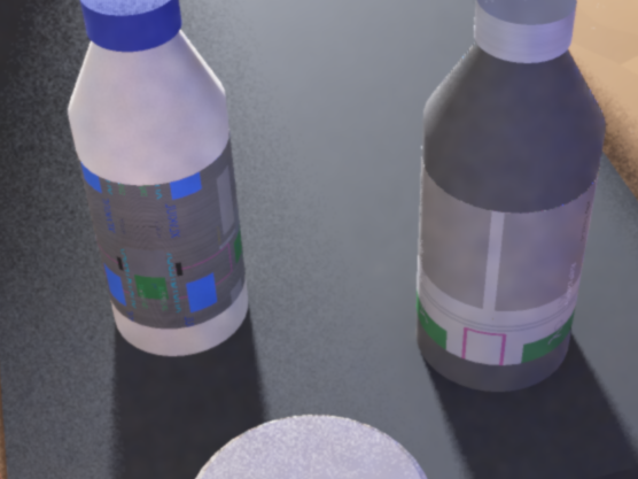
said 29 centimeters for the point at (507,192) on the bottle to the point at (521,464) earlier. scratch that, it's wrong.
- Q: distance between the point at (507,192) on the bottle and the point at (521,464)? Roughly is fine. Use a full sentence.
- A straight line from the point at (507,192) on the bottle to the point at (521,464) would be 10 centimeters long.
